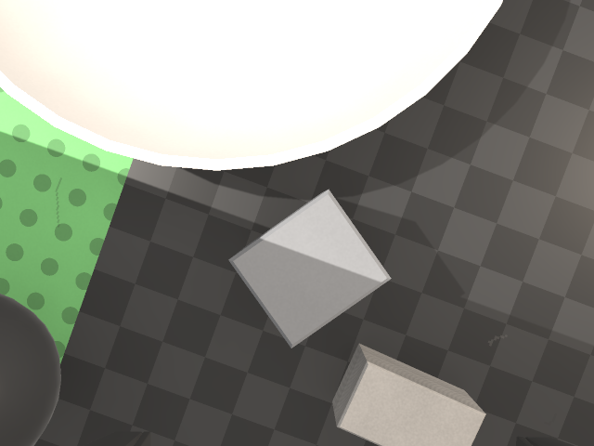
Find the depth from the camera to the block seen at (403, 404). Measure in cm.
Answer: 14.5 centimetres.
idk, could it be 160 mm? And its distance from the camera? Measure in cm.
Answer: 14.5 centimetres.
